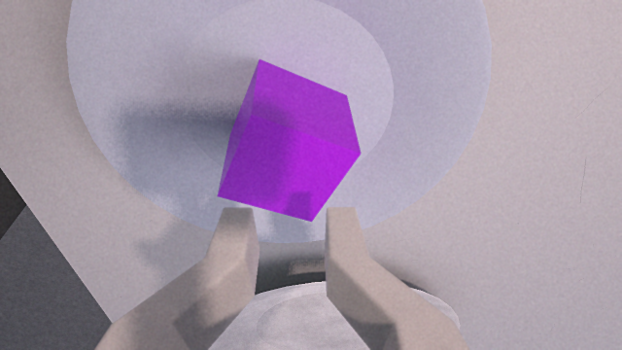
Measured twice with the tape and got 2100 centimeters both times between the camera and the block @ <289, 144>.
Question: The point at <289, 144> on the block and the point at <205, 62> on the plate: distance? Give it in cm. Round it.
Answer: 6 centimeters

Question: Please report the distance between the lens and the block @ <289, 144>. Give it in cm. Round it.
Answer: 2100 centimeters can't be right. It looks like about 14 centimeters.

